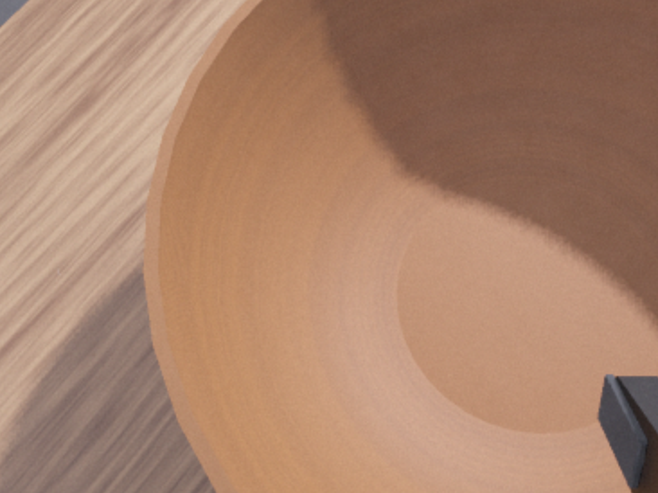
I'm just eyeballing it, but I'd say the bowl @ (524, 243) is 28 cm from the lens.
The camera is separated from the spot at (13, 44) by 25.6 cm.
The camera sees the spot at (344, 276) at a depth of 21 cm.
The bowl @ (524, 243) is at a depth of 21.5 cm.
